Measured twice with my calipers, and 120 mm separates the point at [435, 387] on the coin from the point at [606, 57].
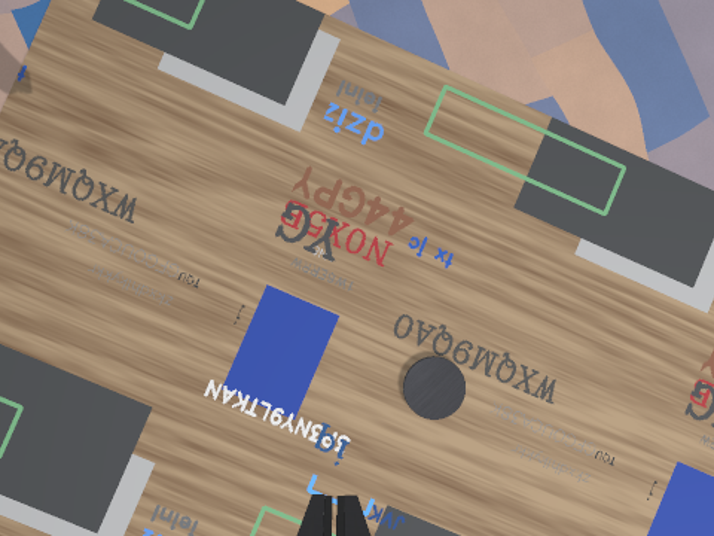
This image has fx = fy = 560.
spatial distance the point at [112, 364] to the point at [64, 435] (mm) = 26
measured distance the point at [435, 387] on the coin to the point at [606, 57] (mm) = 120
